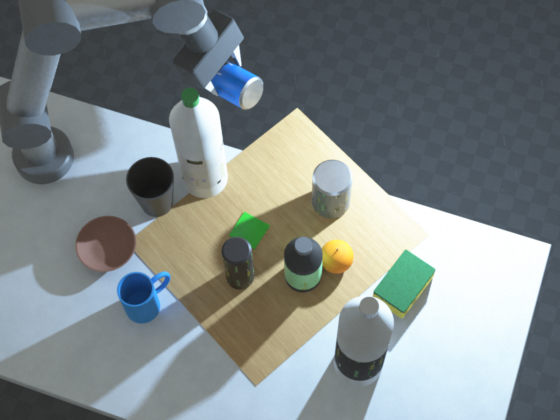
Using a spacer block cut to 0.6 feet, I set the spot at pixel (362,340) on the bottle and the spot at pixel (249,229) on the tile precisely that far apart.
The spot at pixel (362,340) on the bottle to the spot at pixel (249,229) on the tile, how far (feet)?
0.6 feet
